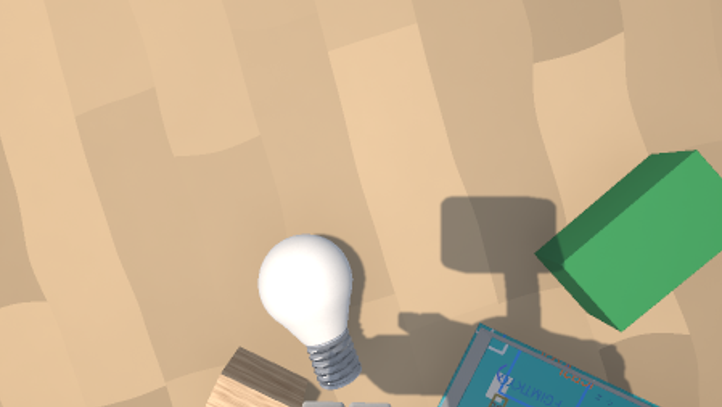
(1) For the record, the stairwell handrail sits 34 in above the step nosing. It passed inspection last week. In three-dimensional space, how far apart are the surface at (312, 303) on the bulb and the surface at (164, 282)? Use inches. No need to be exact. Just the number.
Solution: 4
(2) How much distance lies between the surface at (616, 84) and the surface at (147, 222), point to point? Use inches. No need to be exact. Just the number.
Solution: 12
